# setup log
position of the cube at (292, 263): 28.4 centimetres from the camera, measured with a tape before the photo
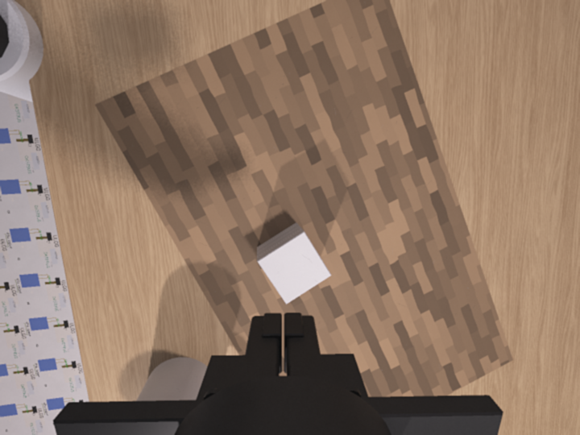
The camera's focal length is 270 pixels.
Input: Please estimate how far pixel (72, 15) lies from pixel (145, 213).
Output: Roughly 21 centimetres
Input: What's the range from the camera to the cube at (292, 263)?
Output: 28.4 centimetres
